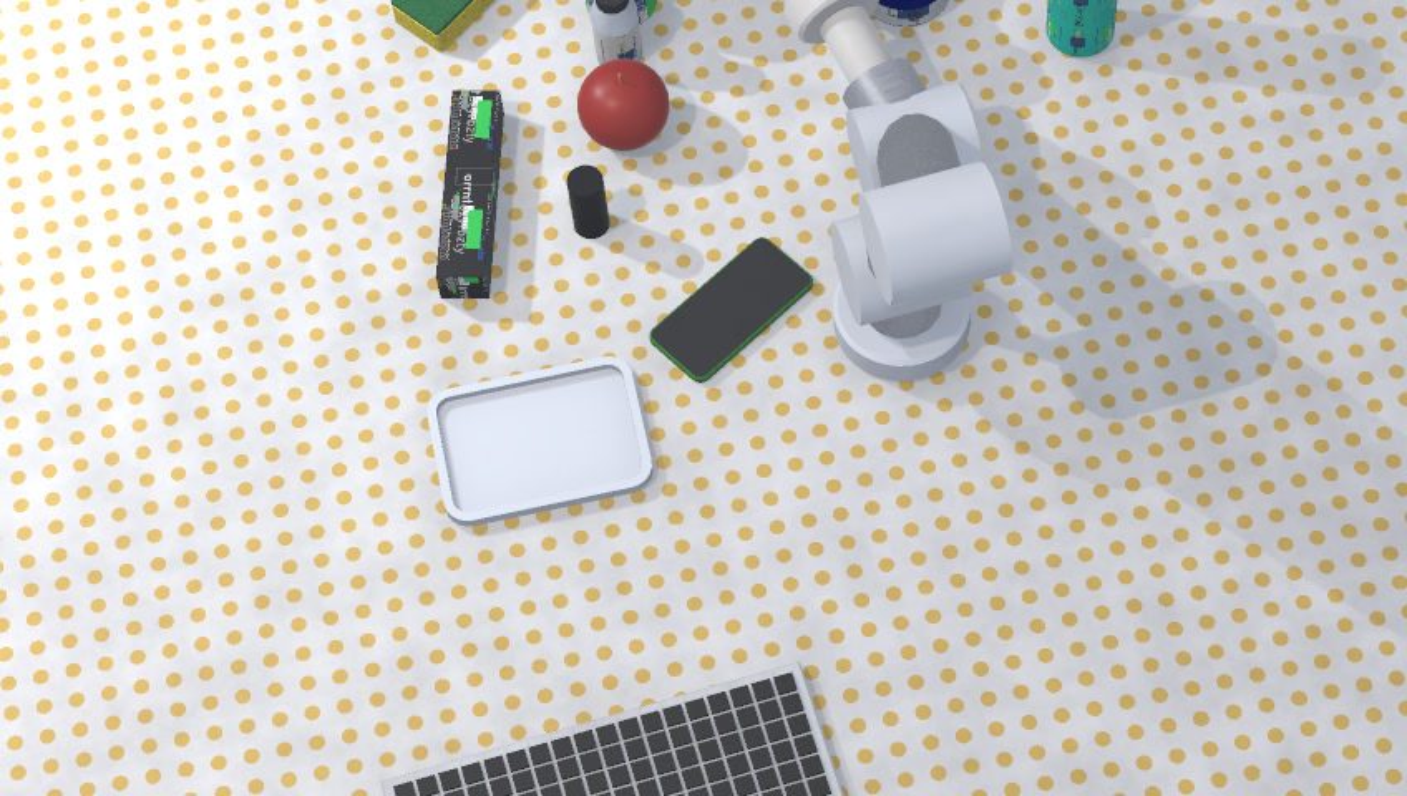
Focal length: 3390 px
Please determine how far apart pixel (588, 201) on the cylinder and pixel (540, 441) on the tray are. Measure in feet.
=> 0.7 feet
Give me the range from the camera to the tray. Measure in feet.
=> 9.6 feet
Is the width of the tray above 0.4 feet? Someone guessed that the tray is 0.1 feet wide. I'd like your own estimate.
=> yes
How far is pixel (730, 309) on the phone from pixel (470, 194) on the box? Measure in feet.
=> 0.8 feet
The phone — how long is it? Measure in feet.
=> 0.5 feet
